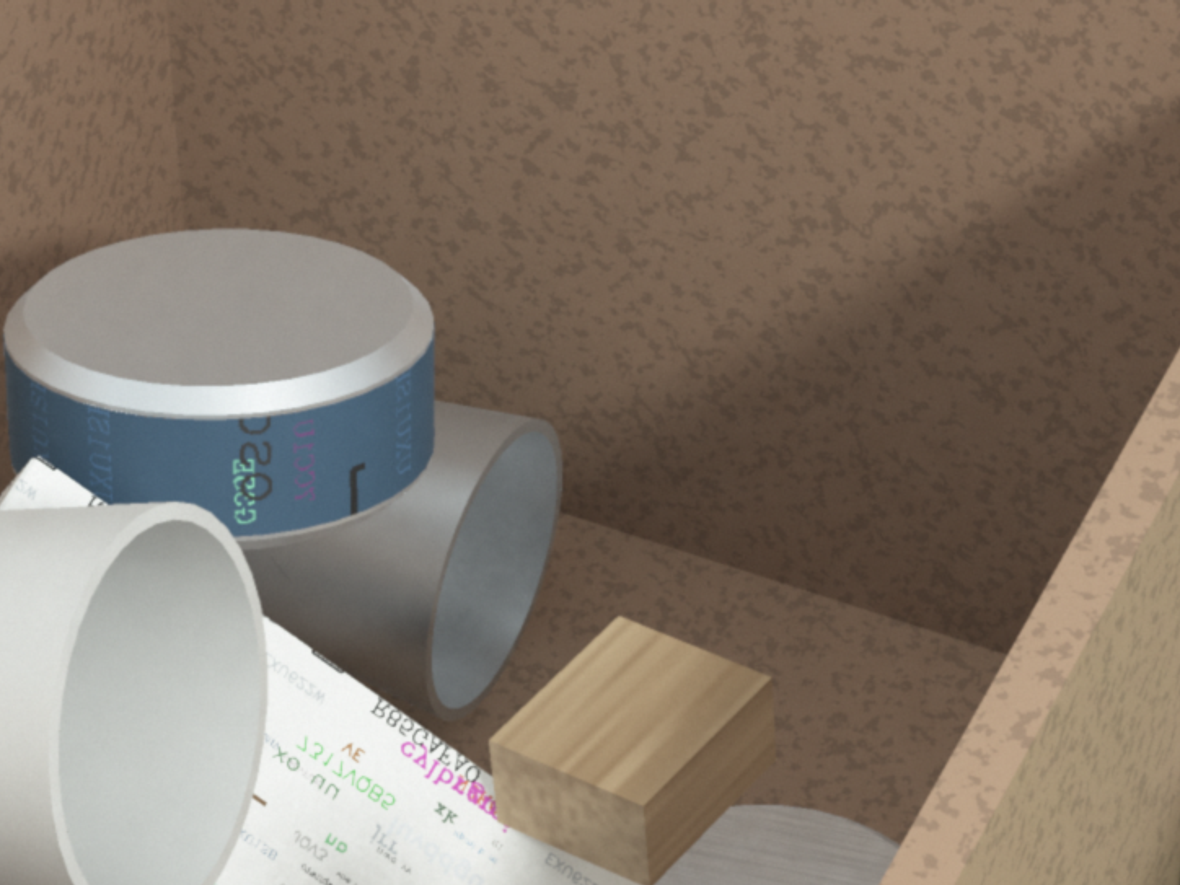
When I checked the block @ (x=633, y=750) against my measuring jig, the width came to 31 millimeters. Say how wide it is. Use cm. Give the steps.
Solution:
Actual size: about 3.1 cm, as given
There's nothing to calculate: the width is 3.1 cm.
